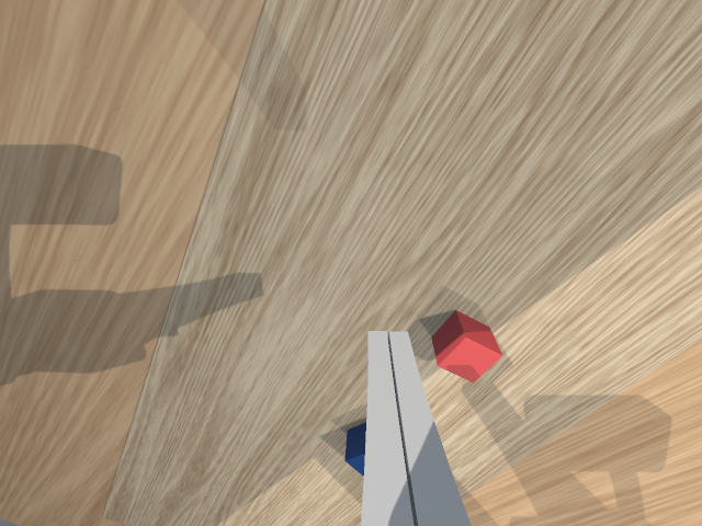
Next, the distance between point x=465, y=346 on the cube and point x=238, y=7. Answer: approximately 7.6 inches
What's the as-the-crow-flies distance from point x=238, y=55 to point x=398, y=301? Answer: approximately 5.9 inches
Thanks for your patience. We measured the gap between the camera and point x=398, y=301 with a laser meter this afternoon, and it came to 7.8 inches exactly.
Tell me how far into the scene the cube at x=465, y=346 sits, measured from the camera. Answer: approximately 7 inches
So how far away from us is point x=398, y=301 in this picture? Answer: 7.8 inches
